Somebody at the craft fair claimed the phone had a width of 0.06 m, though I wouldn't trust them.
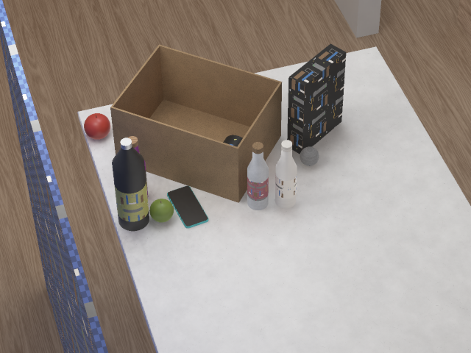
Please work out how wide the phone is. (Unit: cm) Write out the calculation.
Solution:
Depth ≈ 373.3 cm
Endpoints: (176, 213), (198, 201)
Size in the image = √((198 − 176)² + (213 − 201)²) = 25 px
Focal length ≈ 1310 px
Real size = depth × size in the image ÷ focal length = 373.3 × 25 ÷ 1310 = 7.1 cm
